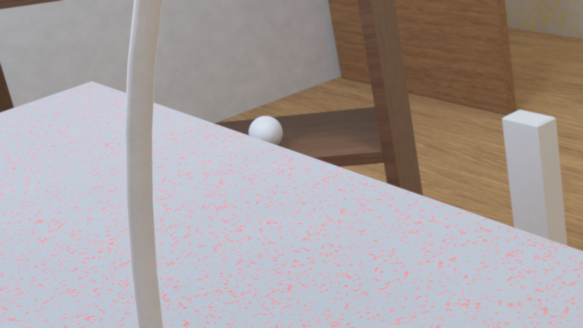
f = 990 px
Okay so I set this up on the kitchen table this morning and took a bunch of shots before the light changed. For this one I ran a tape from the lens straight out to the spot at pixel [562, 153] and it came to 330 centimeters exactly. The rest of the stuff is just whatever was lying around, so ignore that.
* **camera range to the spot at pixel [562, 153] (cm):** 330
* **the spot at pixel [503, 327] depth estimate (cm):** 62.1
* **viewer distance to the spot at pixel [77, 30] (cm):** 386.2
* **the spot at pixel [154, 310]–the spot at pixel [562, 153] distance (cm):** 307
